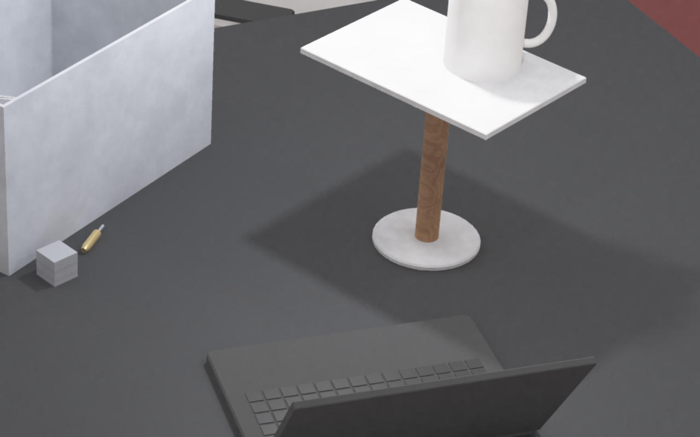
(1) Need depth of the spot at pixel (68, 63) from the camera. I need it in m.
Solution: 2.77
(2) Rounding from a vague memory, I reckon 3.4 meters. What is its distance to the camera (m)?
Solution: 2.77
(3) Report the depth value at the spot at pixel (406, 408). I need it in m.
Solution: 2.05
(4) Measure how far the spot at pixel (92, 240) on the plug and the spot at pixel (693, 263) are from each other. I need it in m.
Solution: 0.71
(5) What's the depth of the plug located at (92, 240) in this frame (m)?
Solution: 2.47
